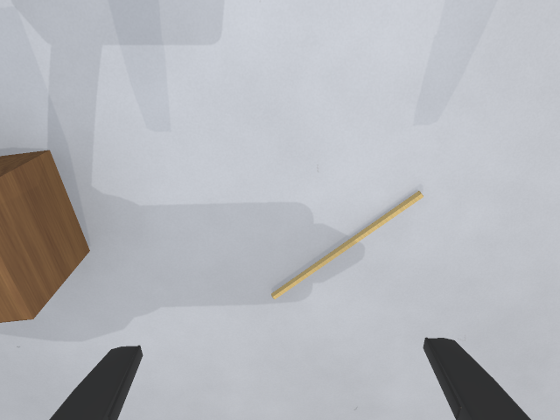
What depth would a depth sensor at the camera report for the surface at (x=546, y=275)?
17 cm
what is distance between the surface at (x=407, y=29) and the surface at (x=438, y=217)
7 cm
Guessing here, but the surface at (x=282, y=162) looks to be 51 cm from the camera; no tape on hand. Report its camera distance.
14 cm
